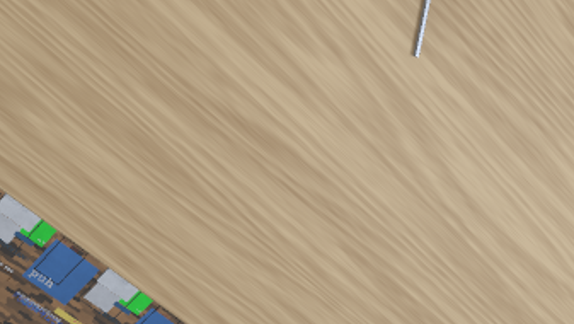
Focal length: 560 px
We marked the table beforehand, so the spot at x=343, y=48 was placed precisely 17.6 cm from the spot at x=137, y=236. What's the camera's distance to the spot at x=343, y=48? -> 34.4 cm
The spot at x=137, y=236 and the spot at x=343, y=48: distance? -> 17.6 cm
